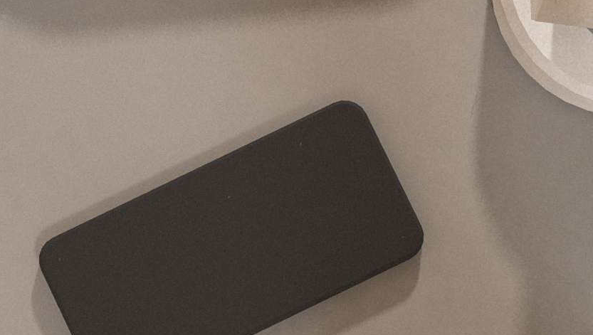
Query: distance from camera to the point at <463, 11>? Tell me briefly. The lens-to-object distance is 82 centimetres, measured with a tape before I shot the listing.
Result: The camera is 82 centimetres from the point at <463, 11>.
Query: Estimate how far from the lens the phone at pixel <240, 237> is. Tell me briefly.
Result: It's 80.3 centimetres away.
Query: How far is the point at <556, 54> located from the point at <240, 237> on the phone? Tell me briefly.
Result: Straight line: 14.7 centimetres.
